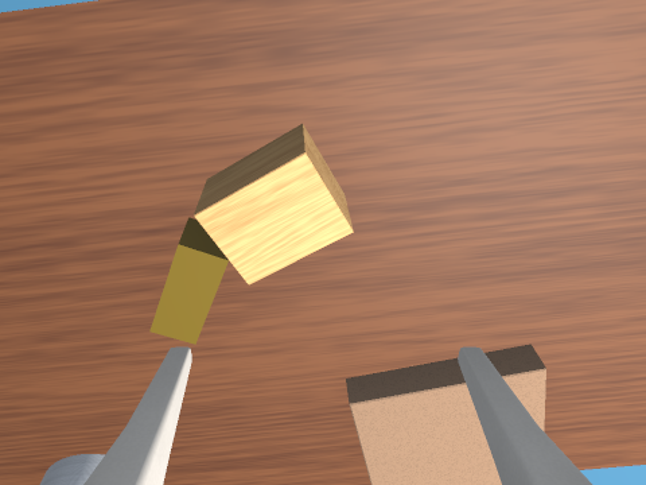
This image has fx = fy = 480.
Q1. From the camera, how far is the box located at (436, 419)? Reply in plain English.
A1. Estimated at 31 centimetres.

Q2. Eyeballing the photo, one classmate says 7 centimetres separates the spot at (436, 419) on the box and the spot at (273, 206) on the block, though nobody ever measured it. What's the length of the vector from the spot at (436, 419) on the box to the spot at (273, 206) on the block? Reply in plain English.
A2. They're about 19 centimetres apart.

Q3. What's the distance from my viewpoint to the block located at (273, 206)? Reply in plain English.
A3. It's about 20 centimetres away.

